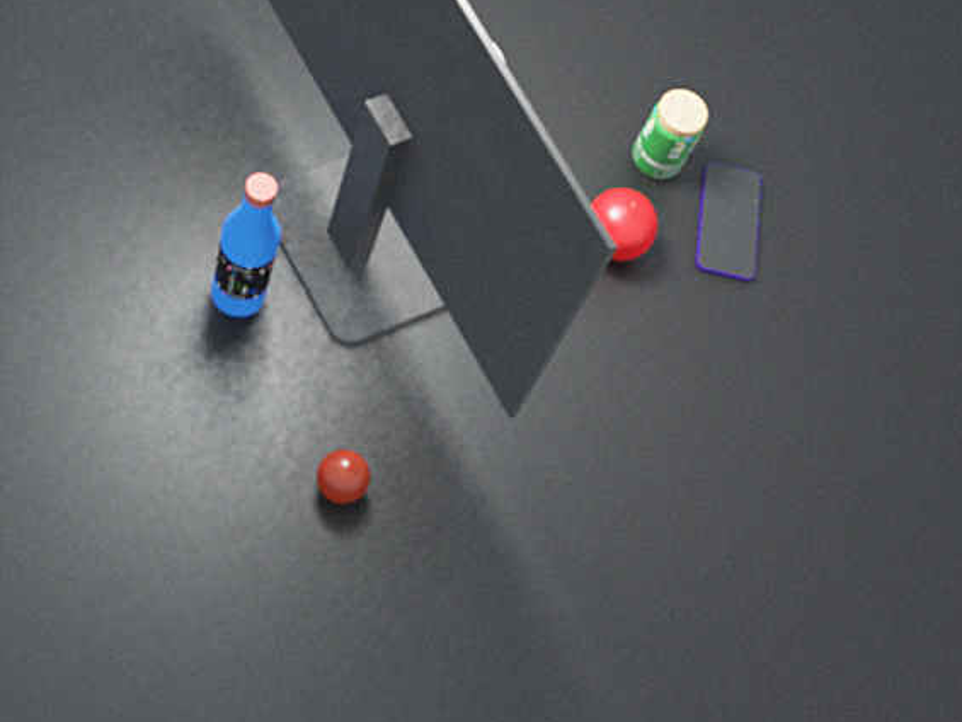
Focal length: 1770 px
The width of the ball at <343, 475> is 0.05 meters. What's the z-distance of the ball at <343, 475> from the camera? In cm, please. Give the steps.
Actual size ≈ 5.0 cm (from the question)
Endpoints: (317, 475), (368, 475)
Size in the image = 368 - 317 = 51 px
Distance = focal length · actual size / size in the image = 1770 · 5.0 / 51 = 173.5 cm
